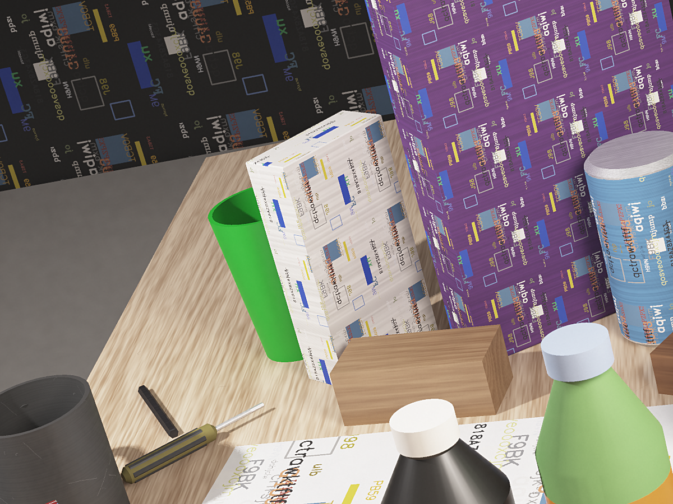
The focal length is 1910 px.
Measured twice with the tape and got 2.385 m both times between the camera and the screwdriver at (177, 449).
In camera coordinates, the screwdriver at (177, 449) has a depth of 2.385 m.
